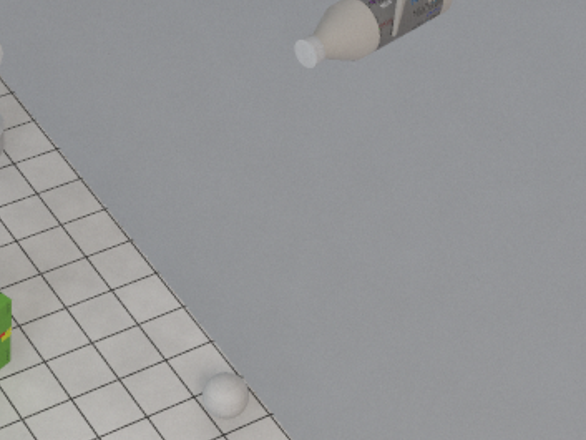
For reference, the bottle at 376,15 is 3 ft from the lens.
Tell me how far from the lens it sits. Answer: 3 ft
